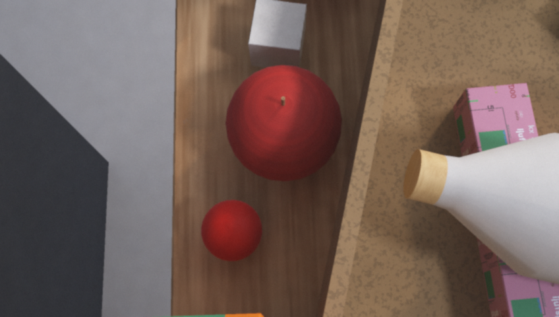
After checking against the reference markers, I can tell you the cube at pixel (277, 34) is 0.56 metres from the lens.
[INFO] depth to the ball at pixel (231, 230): 0.51 metres
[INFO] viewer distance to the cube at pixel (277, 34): 0.56 metres
